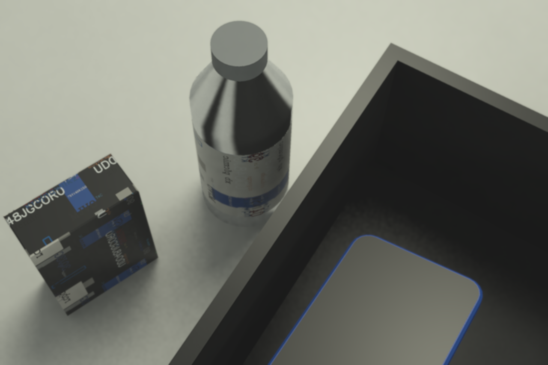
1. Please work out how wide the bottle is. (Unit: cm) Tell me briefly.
About 6cm.
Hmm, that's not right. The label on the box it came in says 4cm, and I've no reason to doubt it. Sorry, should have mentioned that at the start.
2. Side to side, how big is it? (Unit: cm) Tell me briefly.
Using the given value, 4cm.
